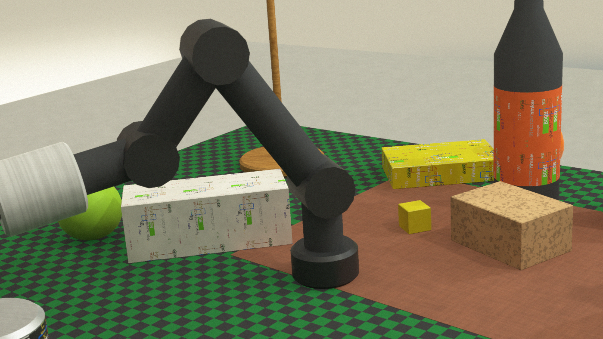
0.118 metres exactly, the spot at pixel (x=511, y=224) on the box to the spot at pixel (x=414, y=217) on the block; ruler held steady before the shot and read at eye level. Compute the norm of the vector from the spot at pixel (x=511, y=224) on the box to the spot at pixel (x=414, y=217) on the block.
0.118 metres
